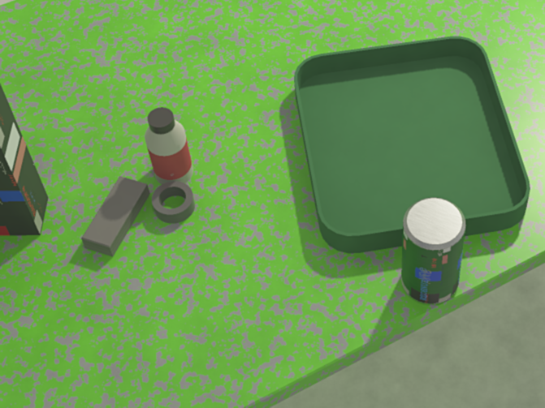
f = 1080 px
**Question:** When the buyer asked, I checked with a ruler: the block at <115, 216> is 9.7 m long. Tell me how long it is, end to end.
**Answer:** Roughly 9.7 centimetres. The 9.7 m figure must have the wrong number or unit.

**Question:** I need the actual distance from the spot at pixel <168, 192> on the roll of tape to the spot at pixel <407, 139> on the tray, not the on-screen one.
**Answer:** 30 centimetres

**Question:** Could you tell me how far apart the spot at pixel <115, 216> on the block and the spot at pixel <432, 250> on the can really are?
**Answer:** 38.8 centimetres

